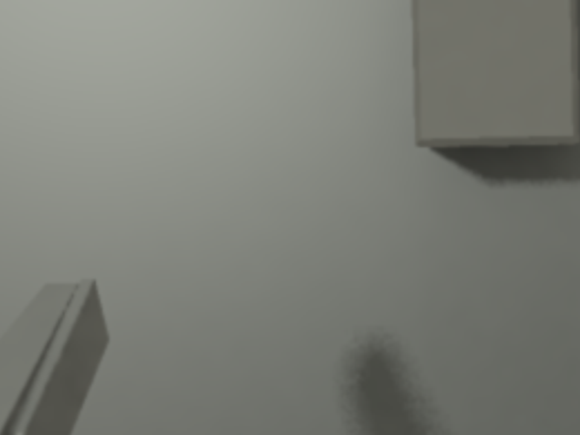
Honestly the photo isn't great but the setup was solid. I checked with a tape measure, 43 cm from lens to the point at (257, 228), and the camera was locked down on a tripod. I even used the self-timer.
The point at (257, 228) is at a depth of 43 cm.
